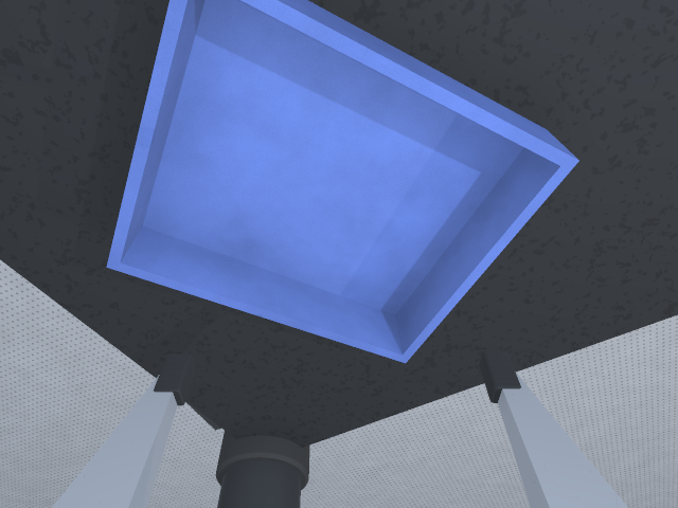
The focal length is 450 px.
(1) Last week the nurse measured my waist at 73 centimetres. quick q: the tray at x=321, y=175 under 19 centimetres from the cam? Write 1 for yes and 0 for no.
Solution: 0
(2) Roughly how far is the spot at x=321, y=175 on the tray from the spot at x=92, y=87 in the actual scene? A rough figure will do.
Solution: 13 centimetres
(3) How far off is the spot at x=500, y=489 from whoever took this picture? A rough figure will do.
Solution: 192 centimetres
